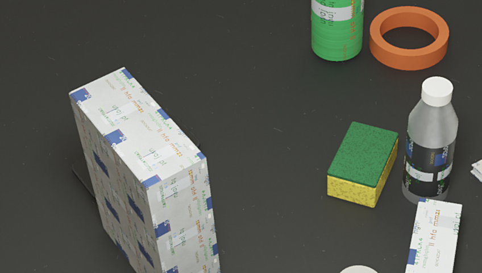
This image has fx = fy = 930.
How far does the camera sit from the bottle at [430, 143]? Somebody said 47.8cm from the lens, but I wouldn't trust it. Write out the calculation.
Physical size ≈ 5.0 cm
Endpoints: (406, 138), (455, 143)
Size in pixels = √((455 − 406)² + (143 − 138)²) = 49 px
Depth = focal length × physical size ÷ size in pixels = 930 × 5.0 ÷ 49 = 94.9 cm
